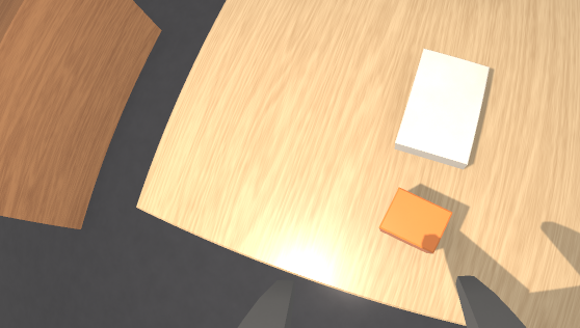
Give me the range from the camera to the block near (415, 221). About 10.6 inches
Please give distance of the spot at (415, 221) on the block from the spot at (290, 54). About 8.9 inches
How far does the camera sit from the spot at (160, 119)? About 50.6 inches
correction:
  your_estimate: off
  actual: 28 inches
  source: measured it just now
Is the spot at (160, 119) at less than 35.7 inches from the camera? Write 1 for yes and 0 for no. 1
